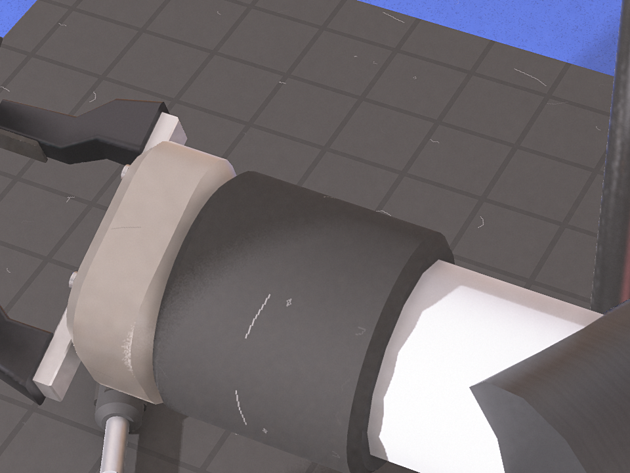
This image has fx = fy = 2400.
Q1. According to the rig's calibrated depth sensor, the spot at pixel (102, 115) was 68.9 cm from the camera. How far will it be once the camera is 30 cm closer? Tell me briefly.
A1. It works out to 38.9 cm.

